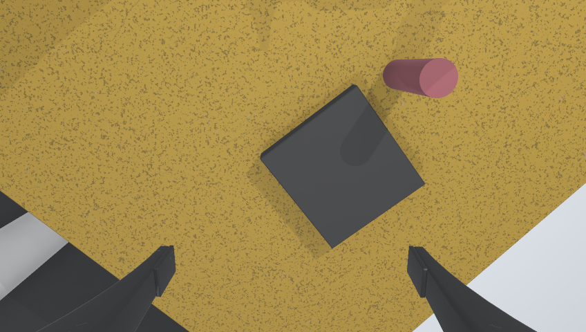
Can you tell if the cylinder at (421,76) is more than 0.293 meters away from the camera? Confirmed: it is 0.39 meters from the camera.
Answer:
yes
